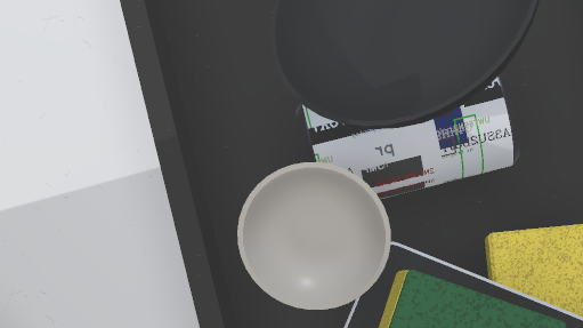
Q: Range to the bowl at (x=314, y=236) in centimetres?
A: roughly 67.7 cm
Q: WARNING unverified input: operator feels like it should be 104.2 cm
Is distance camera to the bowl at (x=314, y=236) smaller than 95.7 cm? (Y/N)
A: Y
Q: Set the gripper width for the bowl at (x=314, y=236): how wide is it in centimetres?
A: roughly 8.5 cm
